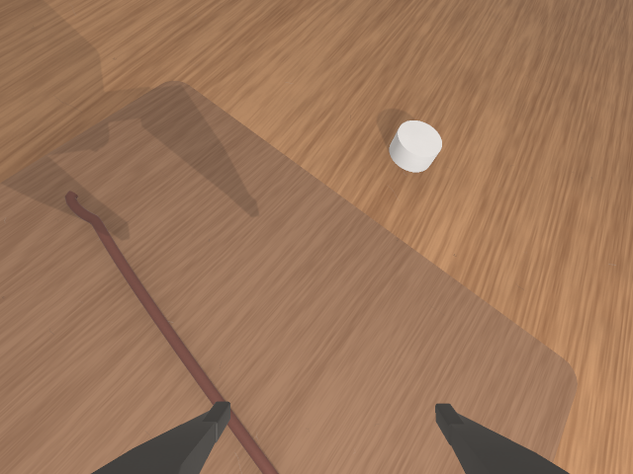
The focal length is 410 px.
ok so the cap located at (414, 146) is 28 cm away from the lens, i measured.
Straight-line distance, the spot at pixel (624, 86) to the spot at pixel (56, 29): 50 cm.
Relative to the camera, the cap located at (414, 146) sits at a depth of 28 cm.
